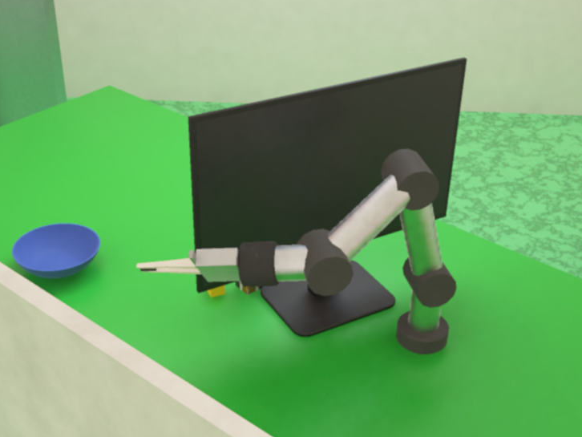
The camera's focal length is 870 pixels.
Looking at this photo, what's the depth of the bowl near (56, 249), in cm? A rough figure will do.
177 centimeters
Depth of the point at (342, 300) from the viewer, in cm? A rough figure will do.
164 centimeters
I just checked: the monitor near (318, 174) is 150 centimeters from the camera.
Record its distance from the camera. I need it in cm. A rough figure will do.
150 centimeters
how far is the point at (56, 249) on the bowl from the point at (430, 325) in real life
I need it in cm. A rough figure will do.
78 centimeters
